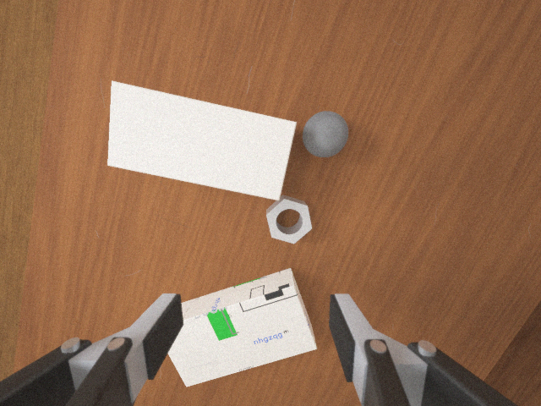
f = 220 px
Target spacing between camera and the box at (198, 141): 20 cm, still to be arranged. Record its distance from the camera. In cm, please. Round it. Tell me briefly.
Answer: It's about 16 cm away.
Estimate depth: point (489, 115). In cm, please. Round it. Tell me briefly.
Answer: I'd say 20 cm.
